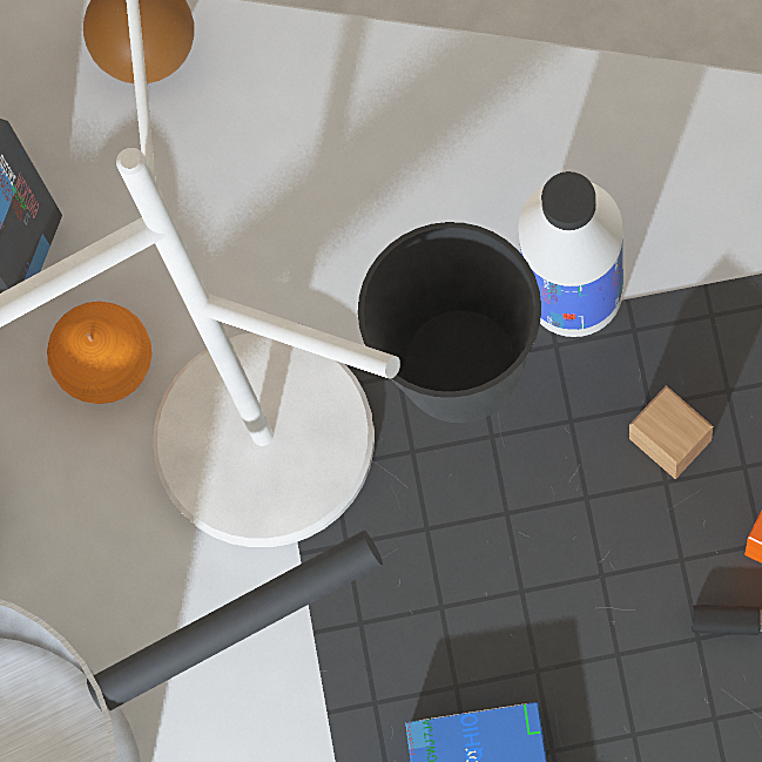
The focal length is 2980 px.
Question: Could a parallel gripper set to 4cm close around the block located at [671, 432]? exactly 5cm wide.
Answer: No.

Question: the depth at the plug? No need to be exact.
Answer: ~210cm.

